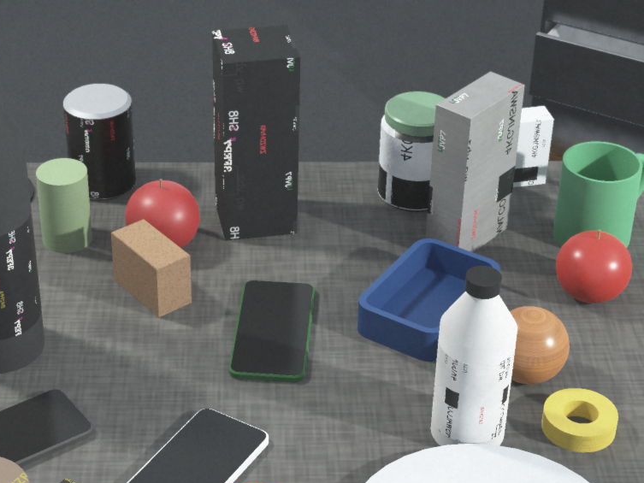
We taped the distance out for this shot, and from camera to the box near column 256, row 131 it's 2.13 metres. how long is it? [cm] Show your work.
Depth ≈ 213.0 cm (from the question)
Edges: (255, 27), (259, 236)
Apparent size = √((259 - 255)² + (236 - 27)²) = 209 px
Focal length ≈ 1540 px
True size = depth · apparent size / focal length = 213.0 · 209 / 1540 = 28.9 cm
